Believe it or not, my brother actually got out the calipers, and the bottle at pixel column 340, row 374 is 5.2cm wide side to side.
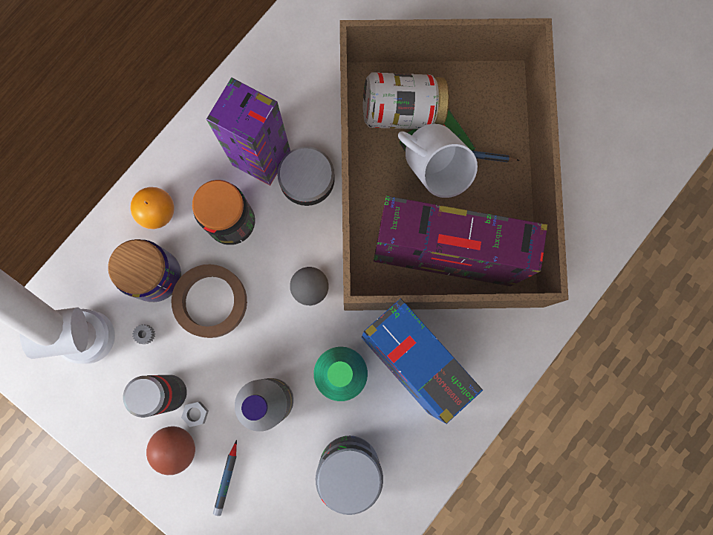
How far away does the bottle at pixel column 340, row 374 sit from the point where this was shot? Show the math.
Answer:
Actual size ~ 5.2 cm, as given
Endpoints: (321, 354), (359, 392)
Apparent size = sqrt((359 - 321)**2 + (392 - 354)**2) = 54 px
Focal length ~ 700 px
Depth = focal length * actual size / apparent size = 700 * 5.2 / 54 = 67.4 cm
